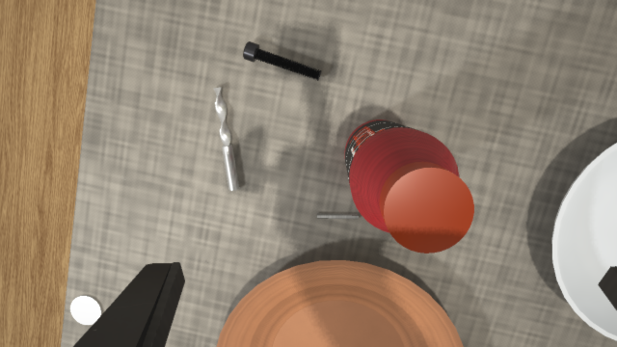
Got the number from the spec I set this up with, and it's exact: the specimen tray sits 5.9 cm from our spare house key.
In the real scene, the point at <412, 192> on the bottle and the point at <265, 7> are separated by 19.4 cm, point to point.
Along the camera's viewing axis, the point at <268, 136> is 28.4 cm out.
